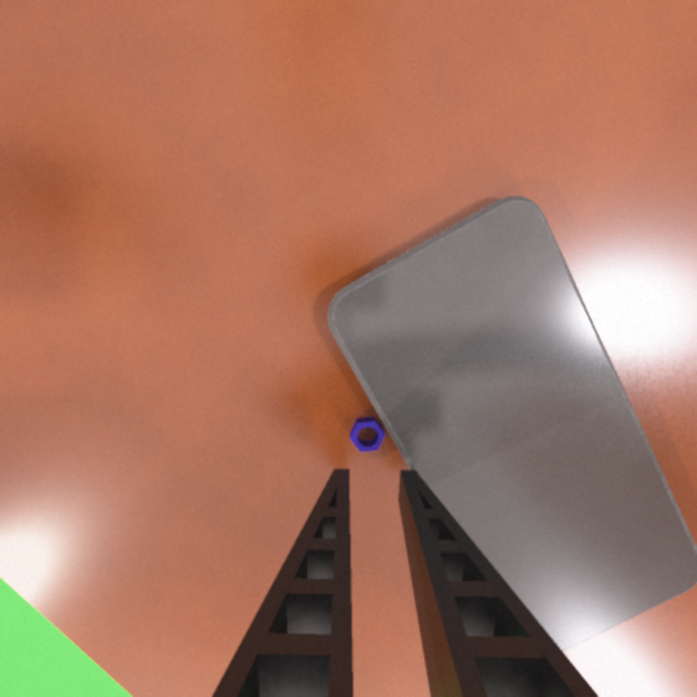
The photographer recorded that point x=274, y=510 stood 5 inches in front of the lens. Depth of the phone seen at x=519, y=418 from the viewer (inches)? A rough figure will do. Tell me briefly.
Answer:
In camera coordinates, the phone seen at x=519, y=418 has a depth of 5 inches.
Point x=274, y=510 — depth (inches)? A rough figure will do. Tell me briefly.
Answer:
The distance between the lens and point x=274, y=510 is 5 inches.
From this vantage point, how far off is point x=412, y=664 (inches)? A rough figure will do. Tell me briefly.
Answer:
Measured from the camera, point x=412, y=664 is 5 inches away.
